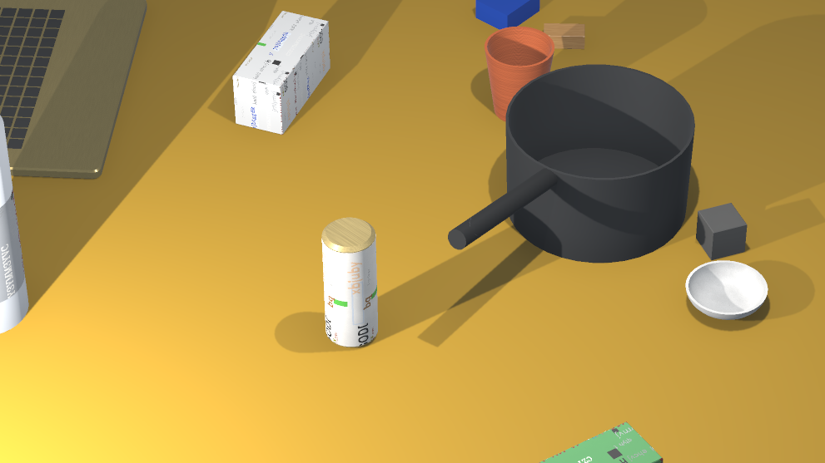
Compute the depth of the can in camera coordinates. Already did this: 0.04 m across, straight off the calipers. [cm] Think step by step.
Physical size ~ 4.0 cm, as given
Edge pixels: (324, 283), (377, 281)
Apparent size = sqrt((377 - 324)**2 + (283 - 281)**2) = 53 px
Focal length ~ 2590 px
Depth = focal length * physical size / apparent size = 2590 * 4.0 / 53 = 195.5 cm
